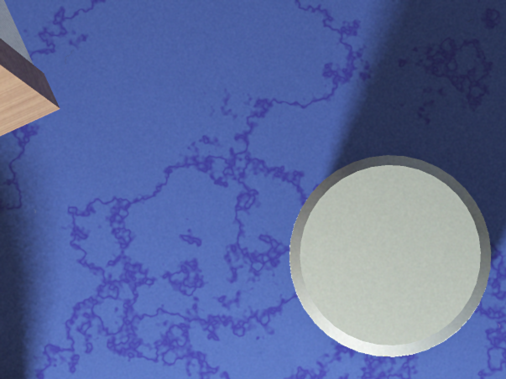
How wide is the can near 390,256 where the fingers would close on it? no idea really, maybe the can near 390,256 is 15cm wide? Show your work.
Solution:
Depth ≈ 70.0 cm
Opposite edges: (289, 255), (490, 255)
Apparent span = 490 - 289 = 201 px
Focal length ≈ 1910 px
True span = depth * apparent span / focal length = 70.0 * 201 / 1910 = 7.4 cm
